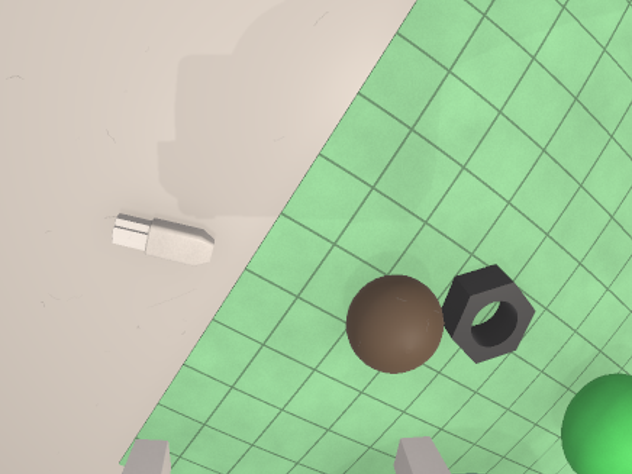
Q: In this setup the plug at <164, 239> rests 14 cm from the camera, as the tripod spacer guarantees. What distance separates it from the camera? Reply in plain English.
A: That's 14 cm.
